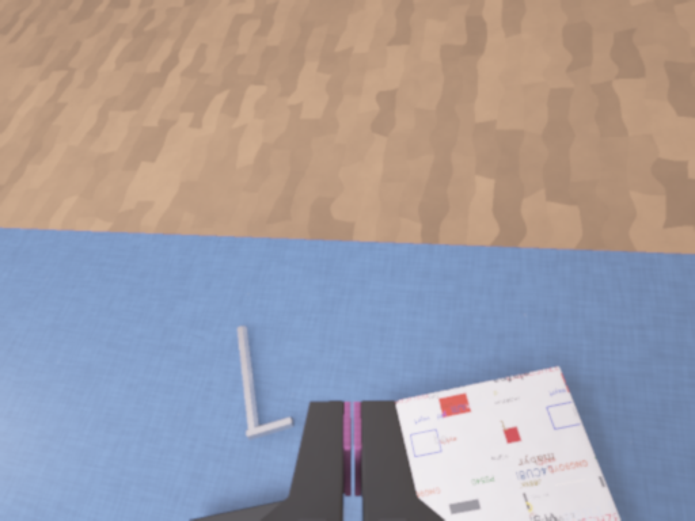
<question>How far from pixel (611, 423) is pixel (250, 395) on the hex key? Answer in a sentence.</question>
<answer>Going straight from pixel (250, 395) on the hex key to pixel (611, 423) covers 24 cm.</answer>
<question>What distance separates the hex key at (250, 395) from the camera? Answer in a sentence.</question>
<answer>The camera depth at the hex key at (250, 395) is 34 cm.</answer>
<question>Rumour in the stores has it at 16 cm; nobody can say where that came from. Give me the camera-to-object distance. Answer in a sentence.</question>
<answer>The camera is separated from the hex key at (250, 395) by 34 cm.</answer>
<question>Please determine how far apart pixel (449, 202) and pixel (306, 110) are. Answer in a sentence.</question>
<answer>Between pixel (449, 202) and pixel (306, 110), the distance is 56 cm.</answer>
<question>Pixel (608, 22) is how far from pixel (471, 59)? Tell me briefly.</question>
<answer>Straight-line distance, pixel (471, 59) to pixel (608, 22): 38 cm.</answer>
